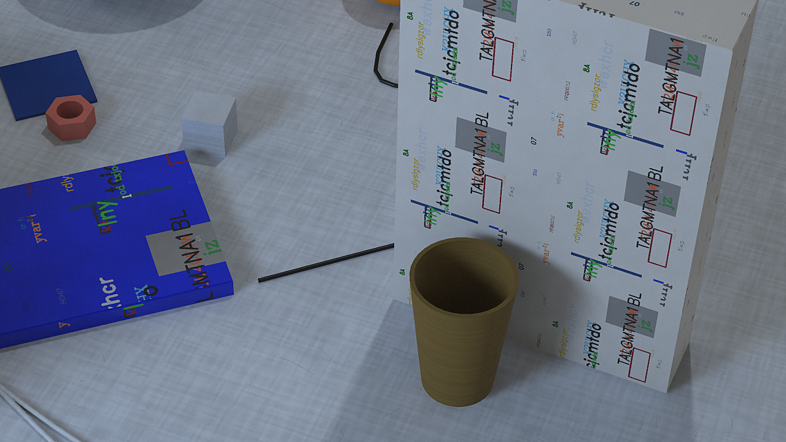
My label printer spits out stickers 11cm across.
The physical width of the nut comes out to 3.6cm.
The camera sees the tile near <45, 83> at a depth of 143.4cm.
